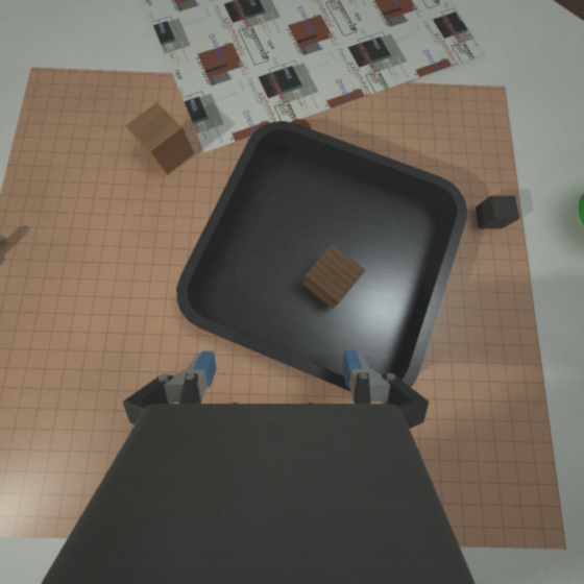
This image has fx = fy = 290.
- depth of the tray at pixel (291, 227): 0.249 m.
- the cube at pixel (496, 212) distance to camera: 0.236 m.
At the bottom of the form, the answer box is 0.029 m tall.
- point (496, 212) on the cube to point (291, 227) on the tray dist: 0.168 m.
